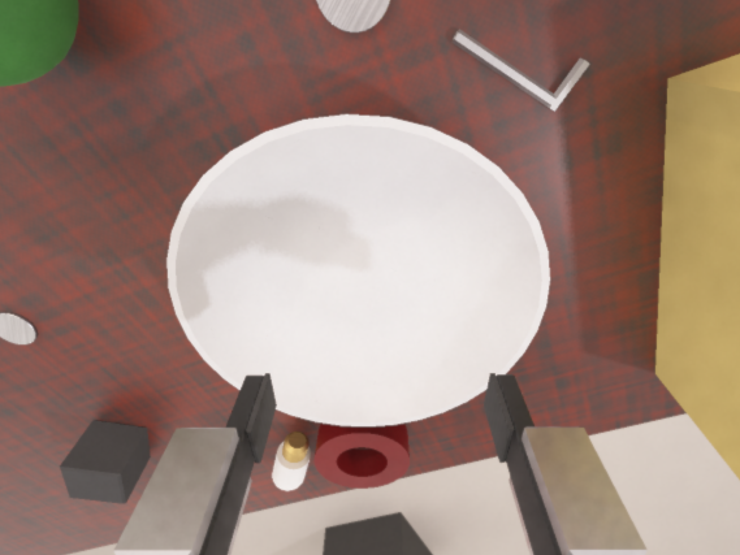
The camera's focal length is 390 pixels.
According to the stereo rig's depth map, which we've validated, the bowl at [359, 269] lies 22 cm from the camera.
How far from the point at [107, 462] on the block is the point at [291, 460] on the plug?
Around 12.9 cm
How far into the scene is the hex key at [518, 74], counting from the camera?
Around 16.3 cm
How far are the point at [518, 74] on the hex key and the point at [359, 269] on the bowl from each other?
Around 12.2 cm
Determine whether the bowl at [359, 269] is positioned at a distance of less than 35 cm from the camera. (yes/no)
Yes
